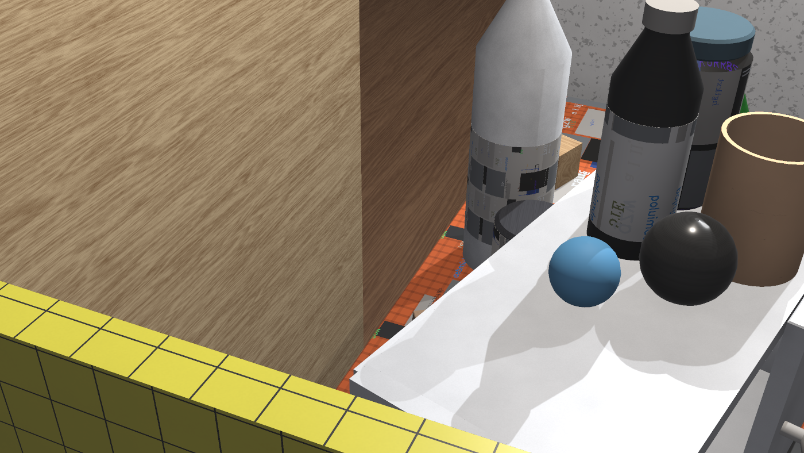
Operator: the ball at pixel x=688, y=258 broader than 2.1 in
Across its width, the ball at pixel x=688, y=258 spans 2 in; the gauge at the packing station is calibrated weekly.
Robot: Nope
